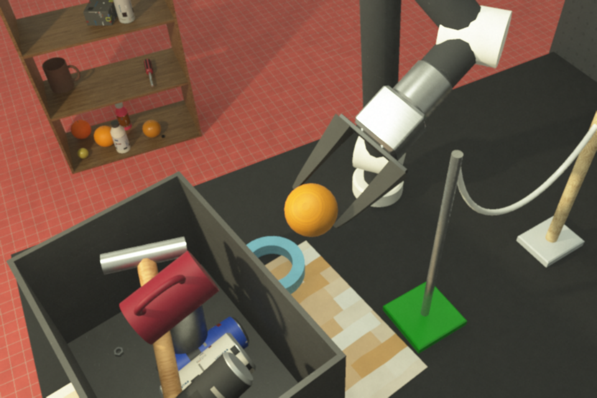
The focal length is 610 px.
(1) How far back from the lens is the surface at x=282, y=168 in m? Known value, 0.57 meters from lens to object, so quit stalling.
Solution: 0.57 meters
